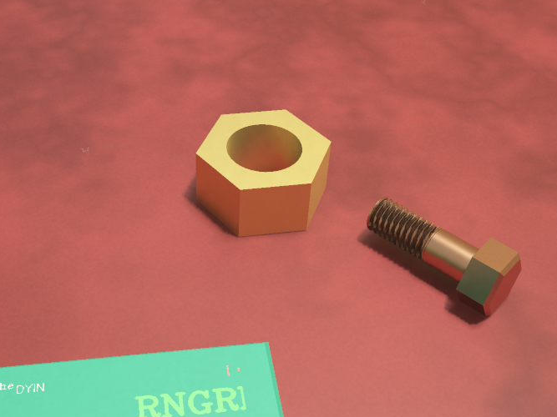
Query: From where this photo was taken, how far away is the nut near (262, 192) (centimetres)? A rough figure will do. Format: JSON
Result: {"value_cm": 22}
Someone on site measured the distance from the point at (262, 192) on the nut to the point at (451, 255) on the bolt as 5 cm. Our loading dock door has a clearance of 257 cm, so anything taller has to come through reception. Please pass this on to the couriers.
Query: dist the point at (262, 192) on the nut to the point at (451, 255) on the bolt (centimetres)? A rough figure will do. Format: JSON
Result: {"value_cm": 5}
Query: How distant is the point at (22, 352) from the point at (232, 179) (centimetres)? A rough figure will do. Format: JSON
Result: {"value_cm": 7}
